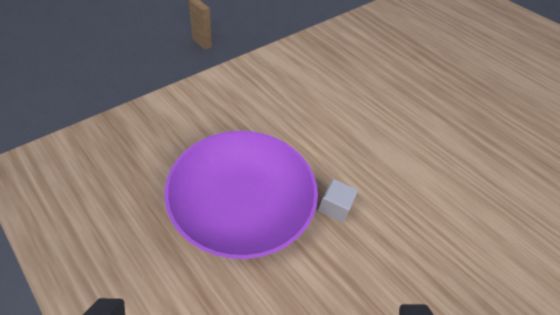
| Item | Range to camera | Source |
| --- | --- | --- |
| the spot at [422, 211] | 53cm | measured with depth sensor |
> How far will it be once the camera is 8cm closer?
45cm
